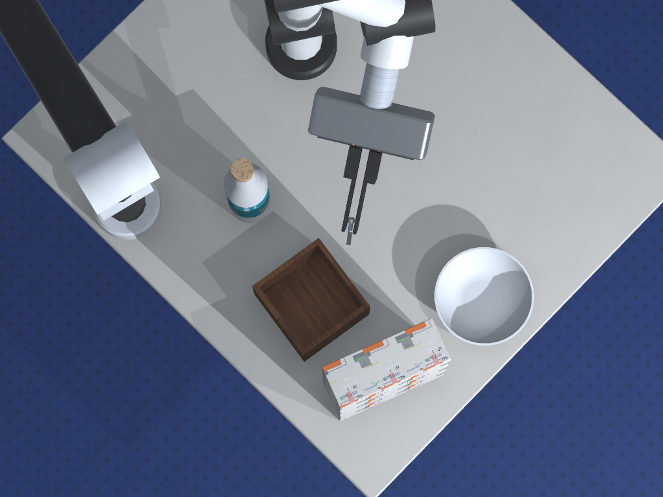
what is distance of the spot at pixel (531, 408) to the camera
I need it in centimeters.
347 cm

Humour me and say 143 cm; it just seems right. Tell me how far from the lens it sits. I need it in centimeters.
347 cm

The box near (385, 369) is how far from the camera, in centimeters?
265 cm

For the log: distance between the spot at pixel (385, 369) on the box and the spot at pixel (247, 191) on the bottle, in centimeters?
31 cm

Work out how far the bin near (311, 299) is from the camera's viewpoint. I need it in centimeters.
286 cm

